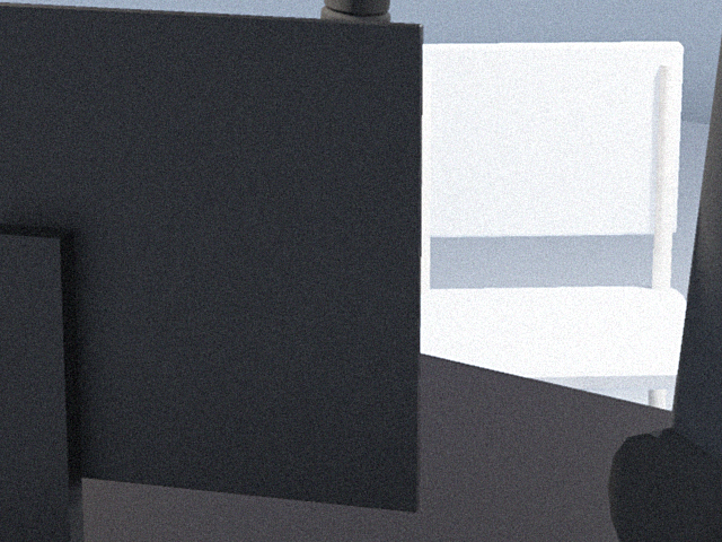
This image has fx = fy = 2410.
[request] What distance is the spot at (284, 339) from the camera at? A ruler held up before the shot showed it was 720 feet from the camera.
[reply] 720 feet can't be right. It looks like about 5.4 feet.
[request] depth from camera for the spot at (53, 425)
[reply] 5.5 feet
